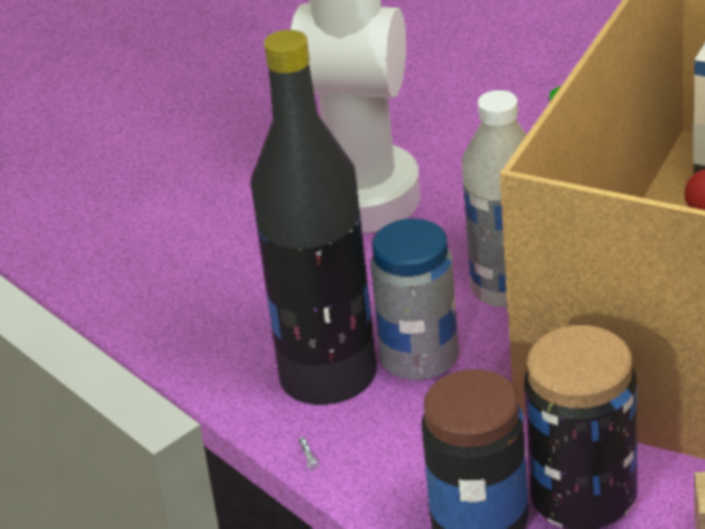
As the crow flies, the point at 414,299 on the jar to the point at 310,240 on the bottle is 0.1 meters.
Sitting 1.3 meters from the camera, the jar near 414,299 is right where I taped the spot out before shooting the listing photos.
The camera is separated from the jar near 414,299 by 1.3 meters.
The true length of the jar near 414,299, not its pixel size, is 0.12 meters.
